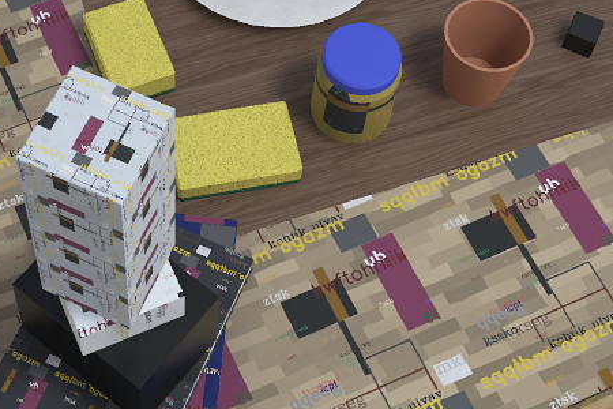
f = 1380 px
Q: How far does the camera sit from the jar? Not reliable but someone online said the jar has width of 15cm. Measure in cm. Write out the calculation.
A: Actual size ≈ 7.1 cm
Edges: (316, 72), (395, 93)
Size in the image = sqrt((395 - 316)^2 + (93 - 72)^2) = 82 px
Distance from the camera = focal length * actual size / size in the image = 1380 * 7.1 / 82 = 119.5 cm
